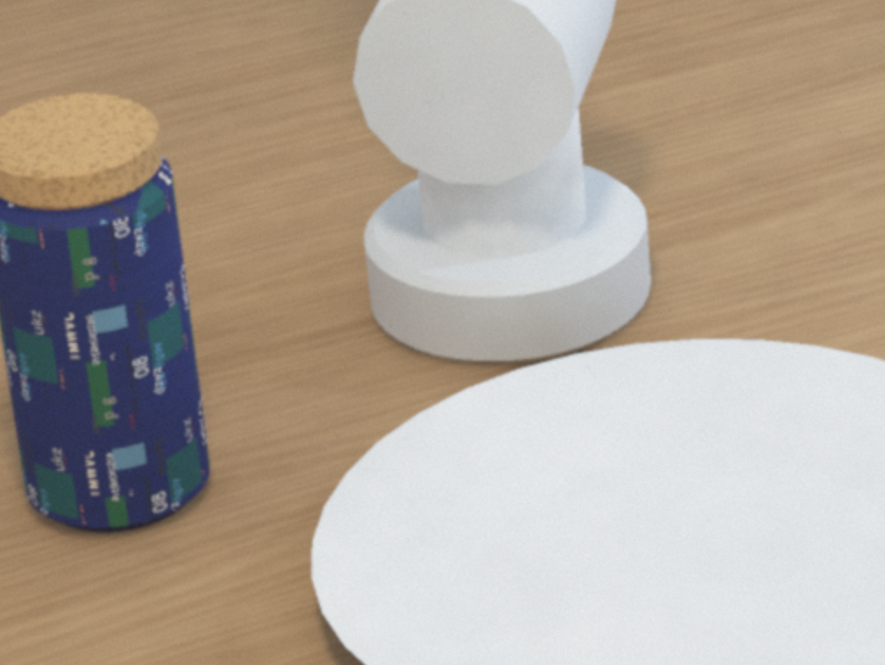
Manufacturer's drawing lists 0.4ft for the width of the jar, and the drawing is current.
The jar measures 0.4ft across.
